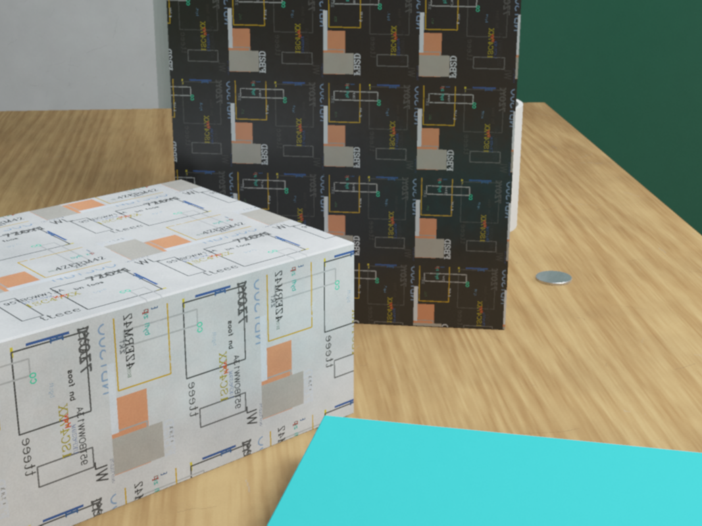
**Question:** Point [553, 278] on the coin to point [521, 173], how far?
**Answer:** about 0.271 meters

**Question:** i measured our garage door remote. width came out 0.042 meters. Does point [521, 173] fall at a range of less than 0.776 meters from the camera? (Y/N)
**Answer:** N

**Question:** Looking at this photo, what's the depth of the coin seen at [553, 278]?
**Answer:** about 0.796 meters

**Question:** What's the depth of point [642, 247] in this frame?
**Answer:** about 0.863 meters

